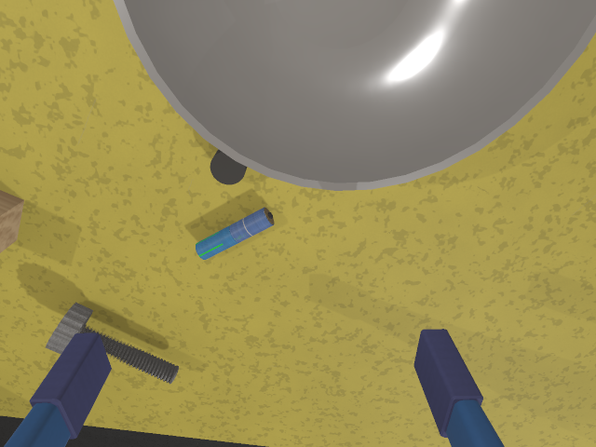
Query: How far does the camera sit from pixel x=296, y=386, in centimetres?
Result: 25.8 centimetres.
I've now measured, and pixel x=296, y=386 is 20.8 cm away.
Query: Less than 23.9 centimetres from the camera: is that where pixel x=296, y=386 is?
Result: Yes.
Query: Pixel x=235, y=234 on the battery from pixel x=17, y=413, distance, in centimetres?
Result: 20.3 centimetres.
